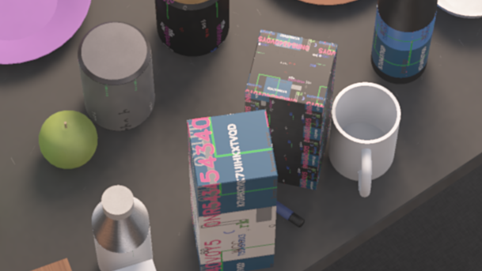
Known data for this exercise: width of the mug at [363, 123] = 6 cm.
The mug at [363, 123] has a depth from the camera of 178 cm.
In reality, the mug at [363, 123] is 6 cm wide.
